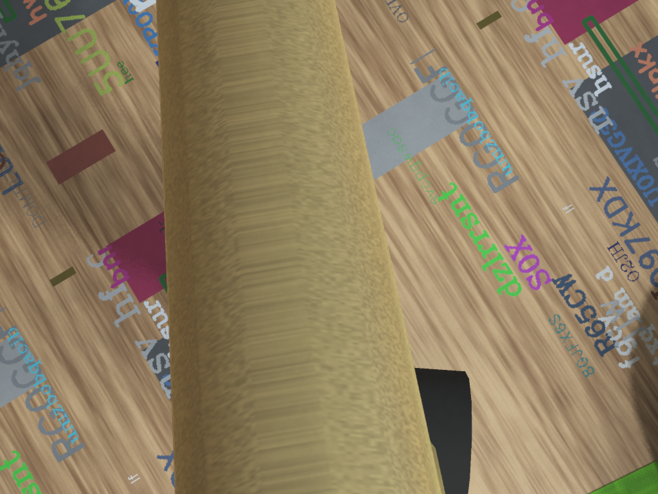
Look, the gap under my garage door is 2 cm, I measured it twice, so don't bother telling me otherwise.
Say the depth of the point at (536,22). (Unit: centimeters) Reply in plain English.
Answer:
About 63.6 cm from the camera.
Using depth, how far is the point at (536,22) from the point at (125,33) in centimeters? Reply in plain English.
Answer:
I get 23.4 cm.
